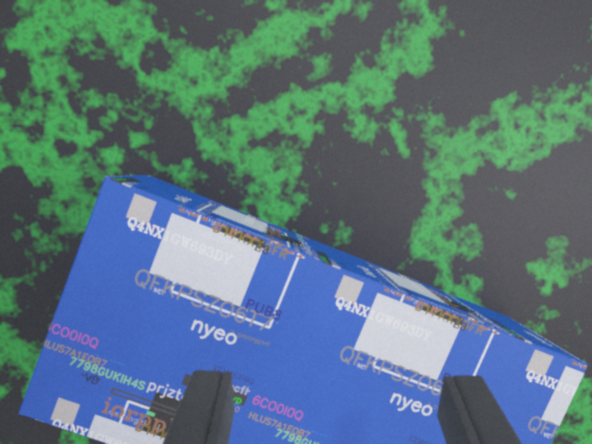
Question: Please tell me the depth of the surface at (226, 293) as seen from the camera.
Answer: 20.2 cm

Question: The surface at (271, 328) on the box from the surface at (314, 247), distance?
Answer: 5.5 cm

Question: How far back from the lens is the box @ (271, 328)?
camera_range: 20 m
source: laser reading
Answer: About 20.5 cm, going by the photo. Is 20 m a typo?

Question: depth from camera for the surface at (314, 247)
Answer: 24.1 cm

